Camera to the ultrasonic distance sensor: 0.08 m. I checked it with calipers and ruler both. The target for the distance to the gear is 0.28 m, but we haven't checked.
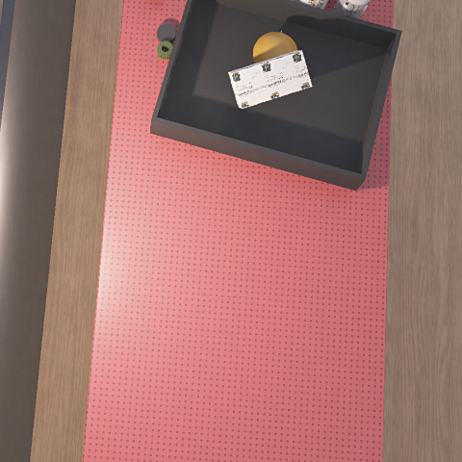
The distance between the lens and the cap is 1.91 m.
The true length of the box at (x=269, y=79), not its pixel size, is 0.13 m.
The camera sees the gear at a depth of 1.91 m.
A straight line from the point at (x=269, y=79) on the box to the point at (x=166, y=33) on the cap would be 0.25 m long.
